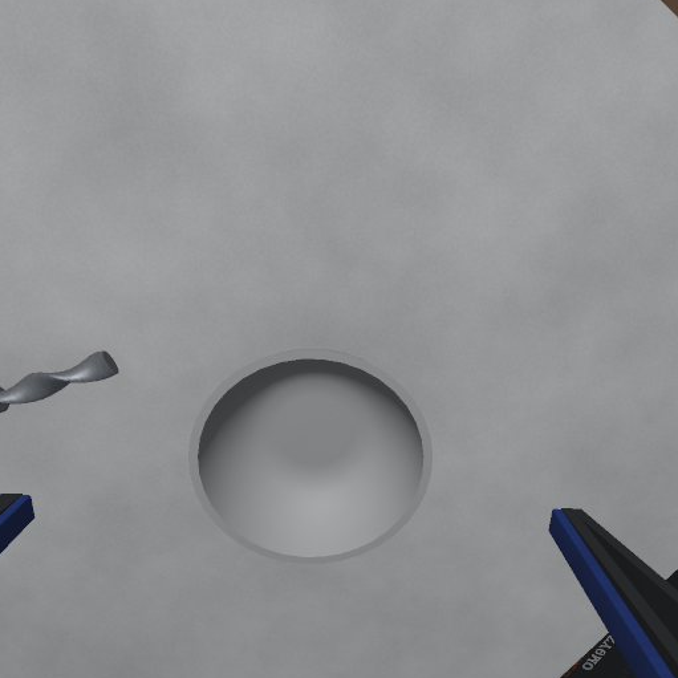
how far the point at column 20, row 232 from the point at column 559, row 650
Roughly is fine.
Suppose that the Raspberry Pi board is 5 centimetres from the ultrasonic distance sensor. 28 centimetres
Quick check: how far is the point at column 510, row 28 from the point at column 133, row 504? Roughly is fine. 21 centimetres
